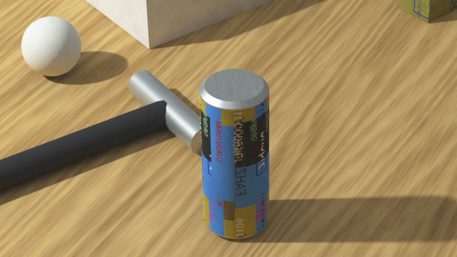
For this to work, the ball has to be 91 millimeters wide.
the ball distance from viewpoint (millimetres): 1180
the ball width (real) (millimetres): 56
